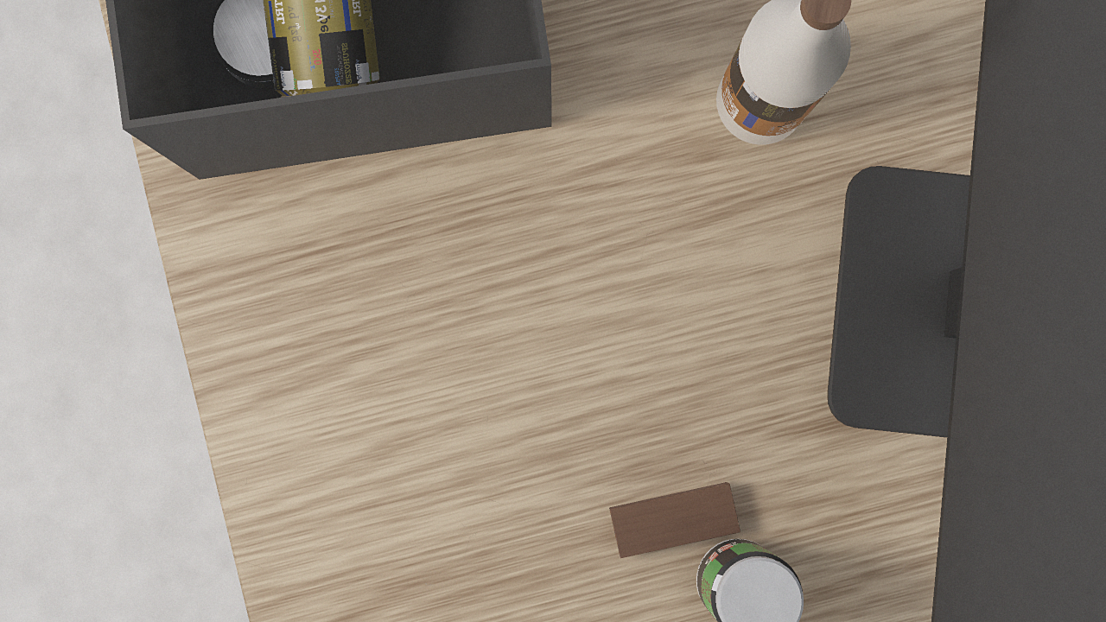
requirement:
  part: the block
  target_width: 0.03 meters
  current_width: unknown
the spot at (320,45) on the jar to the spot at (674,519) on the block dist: 0.47 meters
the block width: 0.042 meters
